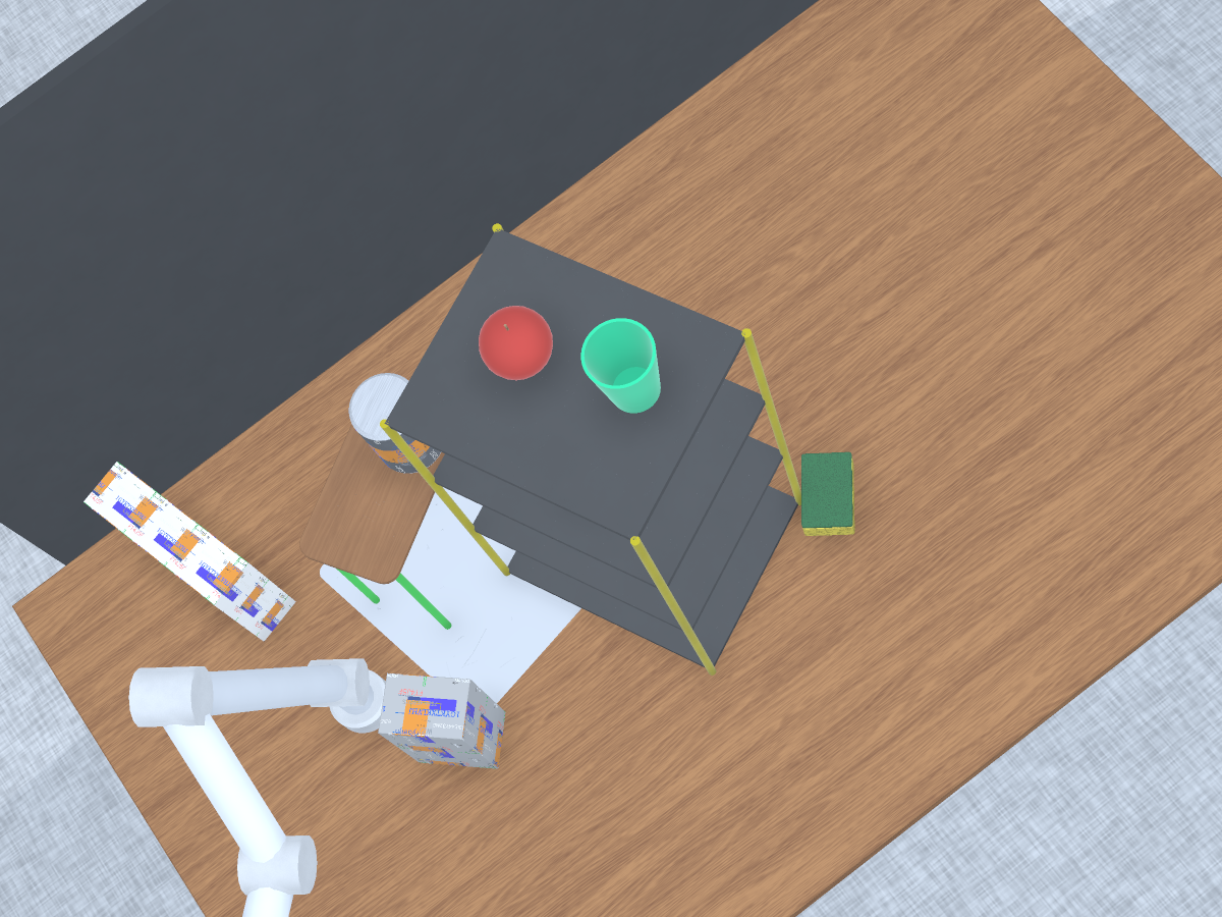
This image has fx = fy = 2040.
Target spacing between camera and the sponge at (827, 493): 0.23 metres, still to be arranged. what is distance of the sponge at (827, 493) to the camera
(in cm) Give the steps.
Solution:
True size ≈ 9.5 cm
Opposite edges: (827, 452), (827, 534)
Size in pixels = 534 - 452 = 82 px
Depth = focal length × true size / size in pixels = 2040 × 9.5 / 82 = 236.3 cm
